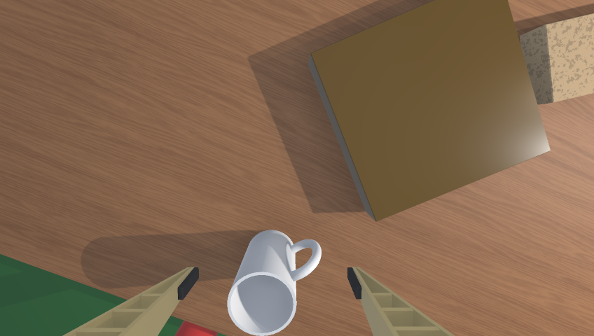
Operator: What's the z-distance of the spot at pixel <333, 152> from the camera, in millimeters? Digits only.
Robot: 319
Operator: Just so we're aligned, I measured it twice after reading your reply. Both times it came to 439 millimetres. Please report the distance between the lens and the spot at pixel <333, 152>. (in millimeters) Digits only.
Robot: 439
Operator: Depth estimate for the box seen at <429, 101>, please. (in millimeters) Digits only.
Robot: 376
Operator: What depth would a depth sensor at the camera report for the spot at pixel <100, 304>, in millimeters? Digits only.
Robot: 1665
